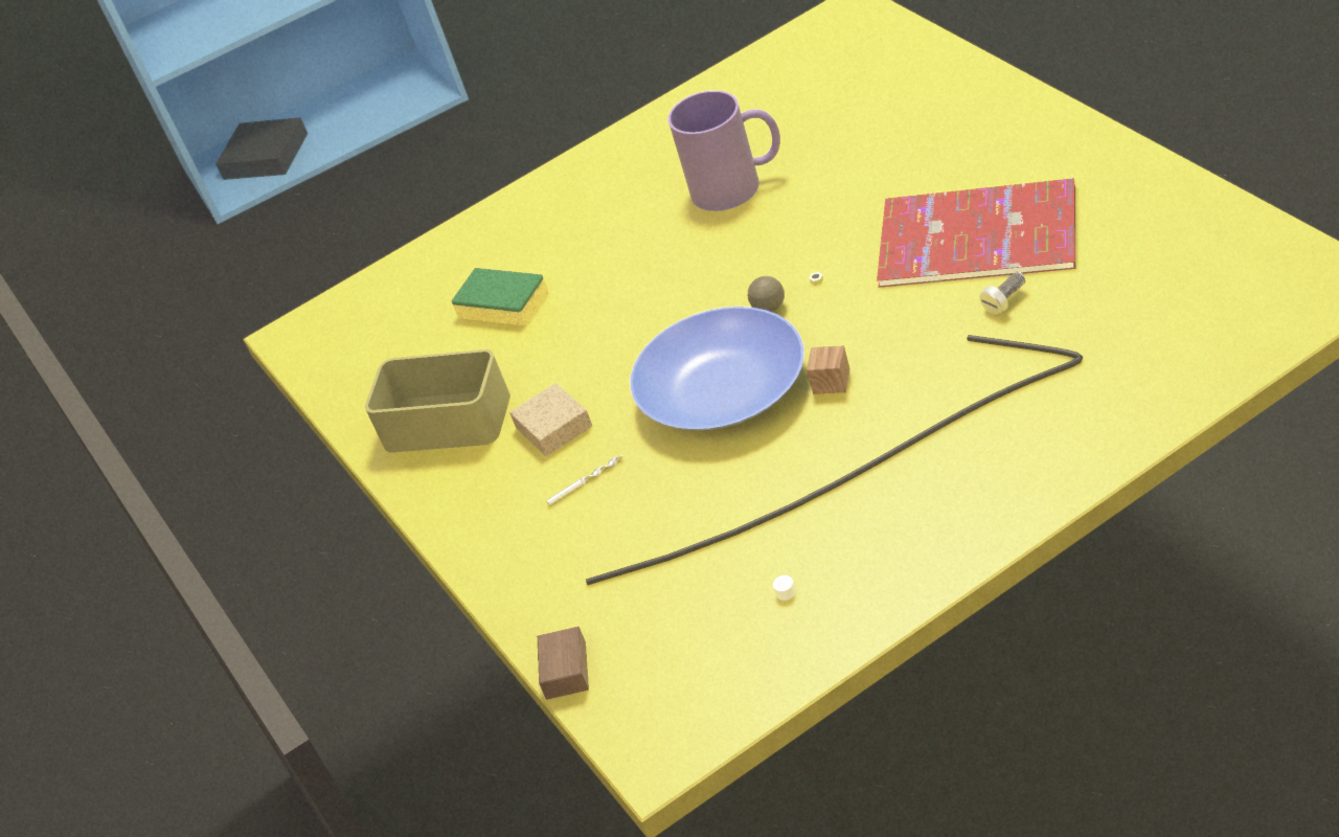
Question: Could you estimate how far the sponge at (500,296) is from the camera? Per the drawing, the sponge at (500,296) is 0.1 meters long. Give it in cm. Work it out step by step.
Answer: True size = 10.0 cm (as stated)
Opposite edges: (457, 292), (542, 300)
Size in the image = √((542 - 457)² + (300 - 292)²) = 85 px
Focal length ≈ 1940 px
Depth = focal length × true size / size in the image = 1940 × 10.0 / 85 = 228.2 cm
